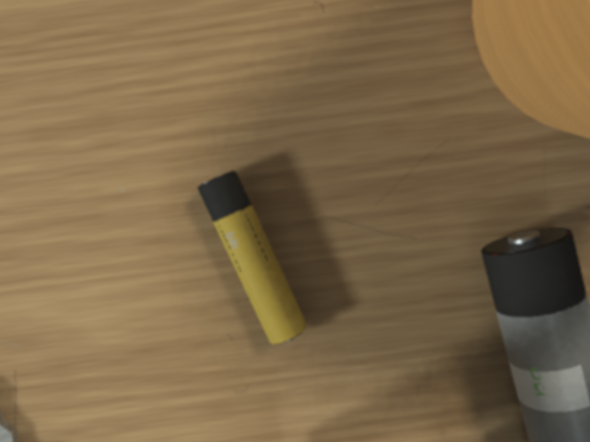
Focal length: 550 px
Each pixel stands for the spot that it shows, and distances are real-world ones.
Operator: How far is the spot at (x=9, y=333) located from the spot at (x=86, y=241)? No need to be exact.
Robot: Roughly 3 centimetres in a straight line.
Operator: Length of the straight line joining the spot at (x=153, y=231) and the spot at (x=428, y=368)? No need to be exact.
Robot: Approximately 8 centimetres.
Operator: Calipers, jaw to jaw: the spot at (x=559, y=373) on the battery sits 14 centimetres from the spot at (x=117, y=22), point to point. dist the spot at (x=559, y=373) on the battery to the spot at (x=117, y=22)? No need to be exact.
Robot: I get 14 centimetres.
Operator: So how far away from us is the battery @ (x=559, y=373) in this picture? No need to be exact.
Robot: The depth is 13 centimetres.
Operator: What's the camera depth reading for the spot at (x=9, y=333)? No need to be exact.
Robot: It's 15 centimetres away.
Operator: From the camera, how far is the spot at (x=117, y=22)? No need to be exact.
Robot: 14 centimetres from the camera.
